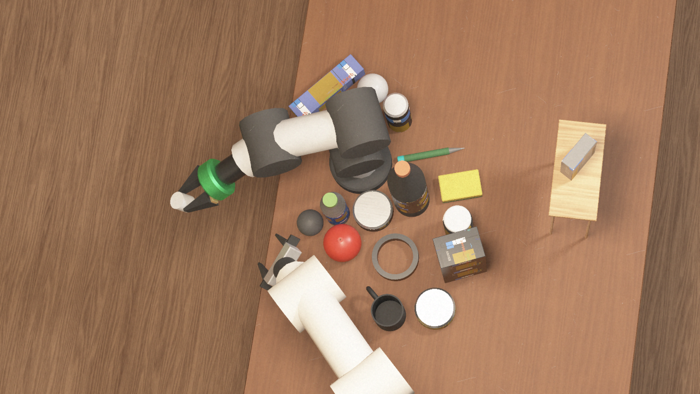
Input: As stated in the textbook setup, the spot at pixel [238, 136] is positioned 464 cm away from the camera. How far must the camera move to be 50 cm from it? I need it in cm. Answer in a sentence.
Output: It works out to 414 cm.
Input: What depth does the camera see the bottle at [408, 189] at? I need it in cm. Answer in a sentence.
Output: It's 355 cm away.
